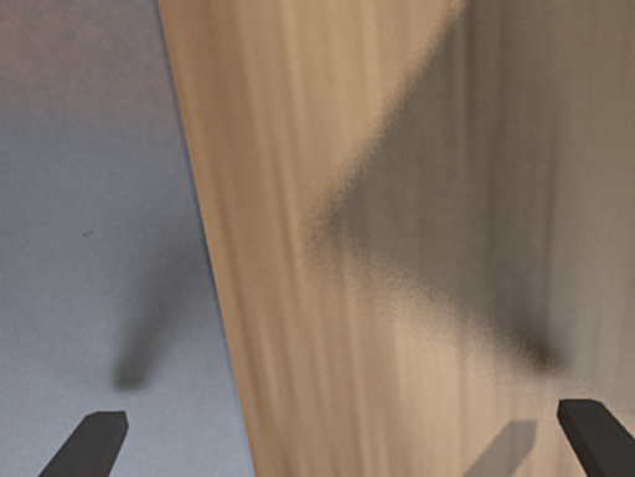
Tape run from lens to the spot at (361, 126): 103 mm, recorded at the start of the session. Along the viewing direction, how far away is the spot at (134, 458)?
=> 135 mm
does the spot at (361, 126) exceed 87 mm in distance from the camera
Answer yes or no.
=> yes
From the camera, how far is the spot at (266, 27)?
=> 96 mm
